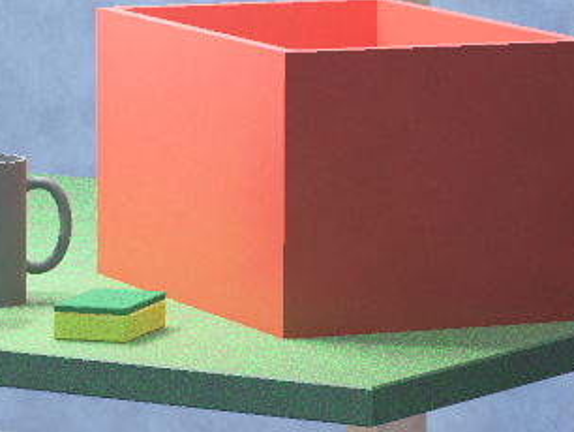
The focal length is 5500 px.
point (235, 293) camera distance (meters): 4.28
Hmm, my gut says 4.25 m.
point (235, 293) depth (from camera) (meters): 4.28
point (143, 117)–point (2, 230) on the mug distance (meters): 0.17
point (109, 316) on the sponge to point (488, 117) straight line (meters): 0.34
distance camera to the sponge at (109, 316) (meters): 4.18
